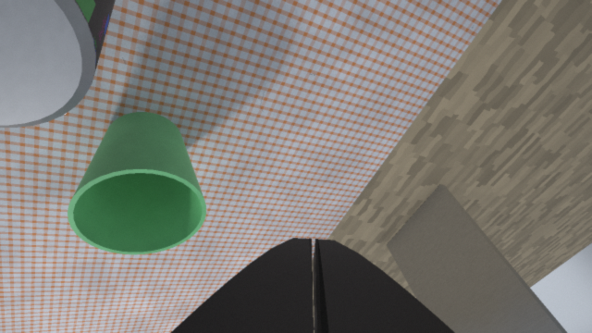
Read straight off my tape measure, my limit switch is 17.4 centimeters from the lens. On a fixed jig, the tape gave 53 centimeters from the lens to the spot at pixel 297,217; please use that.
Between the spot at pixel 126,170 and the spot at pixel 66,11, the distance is 13.2 centimeters.
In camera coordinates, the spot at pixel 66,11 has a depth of 15.3 centimeters.
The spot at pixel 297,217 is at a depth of 53 centimeters.
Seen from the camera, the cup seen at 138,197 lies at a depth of 36 centimeters.
